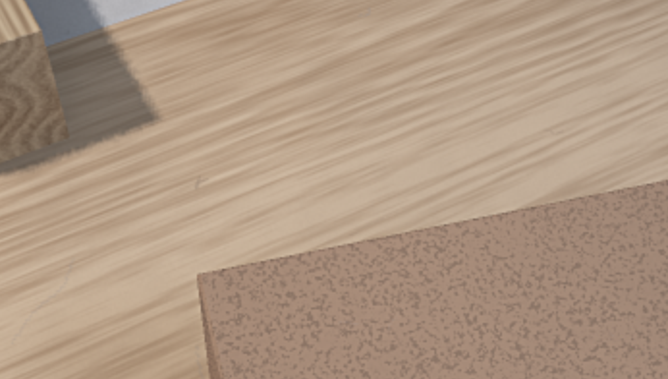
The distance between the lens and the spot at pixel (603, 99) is 0.33 meters.
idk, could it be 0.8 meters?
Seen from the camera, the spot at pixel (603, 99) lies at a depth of 0.33 meters.
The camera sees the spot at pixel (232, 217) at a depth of 0.3 meters.
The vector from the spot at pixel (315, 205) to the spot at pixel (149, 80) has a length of 0.07 meters.
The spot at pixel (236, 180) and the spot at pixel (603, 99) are 0.12 meters apart.
